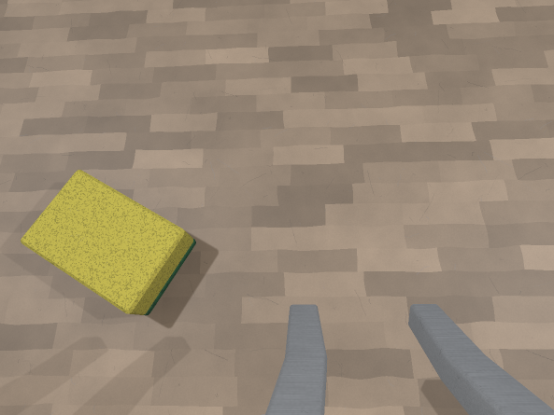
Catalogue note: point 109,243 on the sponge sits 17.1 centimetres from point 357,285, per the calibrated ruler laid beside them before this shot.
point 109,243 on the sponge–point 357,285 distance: 17.1 centimetres
